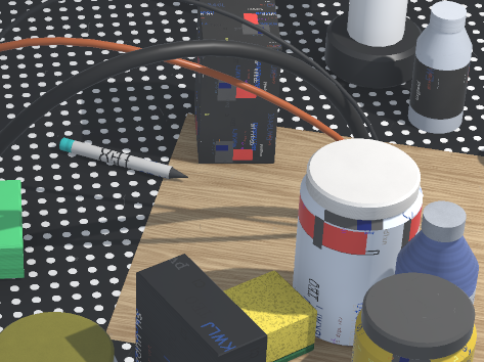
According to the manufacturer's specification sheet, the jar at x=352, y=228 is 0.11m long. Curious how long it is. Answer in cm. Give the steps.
Actual size ≈ 11.0 cm (your figure)
Answer: 11.0 cm
